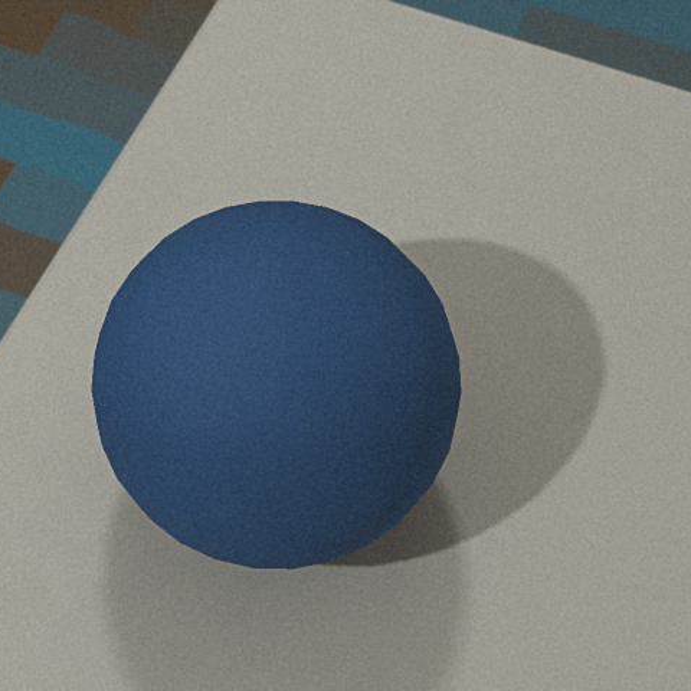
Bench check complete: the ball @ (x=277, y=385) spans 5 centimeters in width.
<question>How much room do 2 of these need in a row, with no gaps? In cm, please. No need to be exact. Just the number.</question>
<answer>10</answer>
